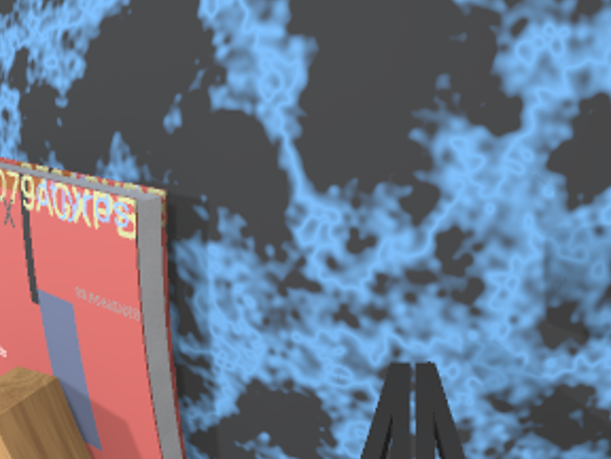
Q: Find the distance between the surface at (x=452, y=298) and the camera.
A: Roughly 12.6 cm
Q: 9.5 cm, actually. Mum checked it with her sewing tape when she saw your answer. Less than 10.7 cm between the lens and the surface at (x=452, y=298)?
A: Yep
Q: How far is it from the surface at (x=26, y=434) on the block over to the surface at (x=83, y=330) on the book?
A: Roughly 4 cm
